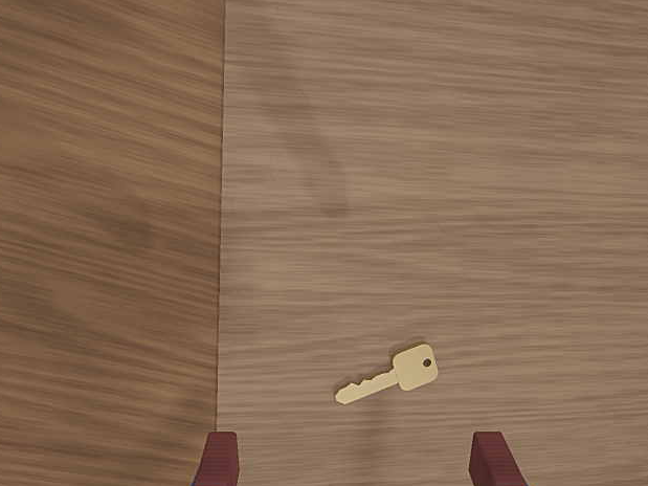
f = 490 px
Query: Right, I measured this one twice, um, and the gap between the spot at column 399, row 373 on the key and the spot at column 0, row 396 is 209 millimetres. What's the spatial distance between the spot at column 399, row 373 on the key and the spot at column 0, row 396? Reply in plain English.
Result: The 3D distance between the spot at column 399, row 373 on the key and the spot at column 0, row 396 comes to 209 millimetres.
